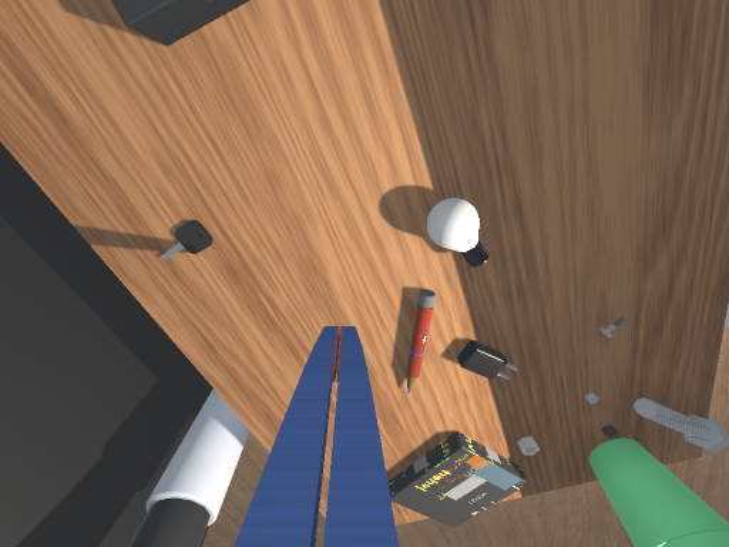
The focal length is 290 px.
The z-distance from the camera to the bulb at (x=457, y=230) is 20 centimetres.
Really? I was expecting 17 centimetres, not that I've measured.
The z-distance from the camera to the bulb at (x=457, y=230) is 20 centimetres.
